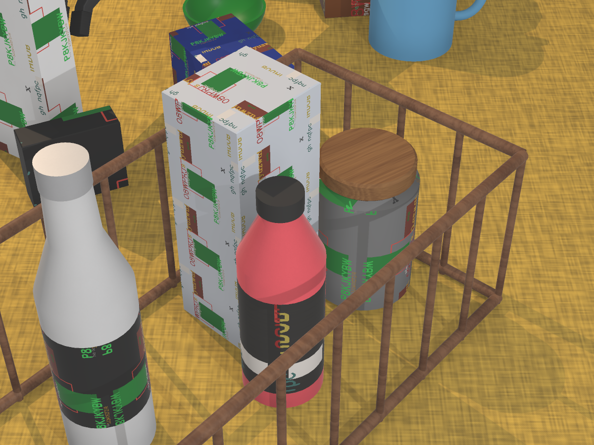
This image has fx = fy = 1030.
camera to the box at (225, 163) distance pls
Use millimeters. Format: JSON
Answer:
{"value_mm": 647}
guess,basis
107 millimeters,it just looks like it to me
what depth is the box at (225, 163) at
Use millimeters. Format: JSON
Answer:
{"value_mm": 647}
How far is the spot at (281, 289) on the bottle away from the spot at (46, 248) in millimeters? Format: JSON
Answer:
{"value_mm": 147}
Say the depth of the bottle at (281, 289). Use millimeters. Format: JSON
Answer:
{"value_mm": 640}
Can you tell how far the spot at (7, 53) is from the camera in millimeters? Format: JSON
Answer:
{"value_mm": 851}
